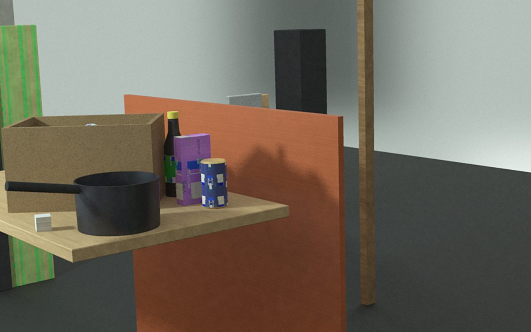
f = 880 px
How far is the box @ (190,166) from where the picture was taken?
~2.3 m
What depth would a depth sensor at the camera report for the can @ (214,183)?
~2.24 m
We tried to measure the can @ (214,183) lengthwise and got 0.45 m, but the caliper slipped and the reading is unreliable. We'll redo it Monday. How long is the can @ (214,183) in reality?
~0.13 m
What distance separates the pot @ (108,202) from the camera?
~1.99 m
